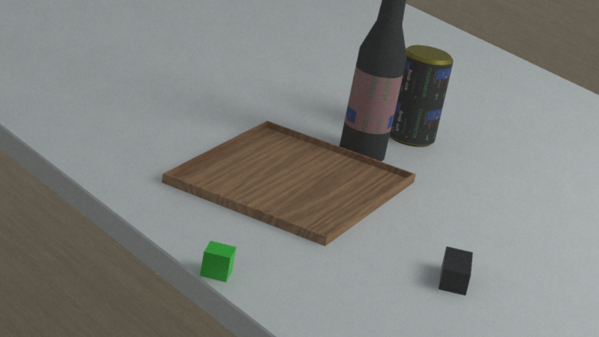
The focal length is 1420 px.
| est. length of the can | 0.13 m |
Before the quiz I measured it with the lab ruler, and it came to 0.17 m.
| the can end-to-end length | 0.17 m |
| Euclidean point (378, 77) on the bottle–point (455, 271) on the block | 0.44 m |
